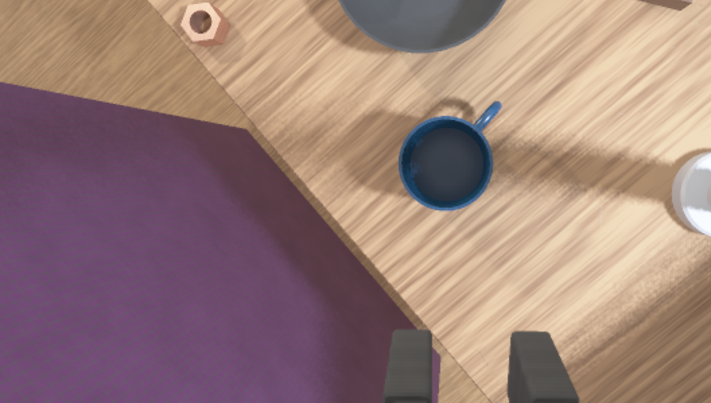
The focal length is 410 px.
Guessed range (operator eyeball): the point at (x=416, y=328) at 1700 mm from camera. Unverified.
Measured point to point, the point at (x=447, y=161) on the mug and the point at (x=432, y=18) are 153 mm apart.
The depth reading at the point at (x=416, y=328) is 1248 mm.
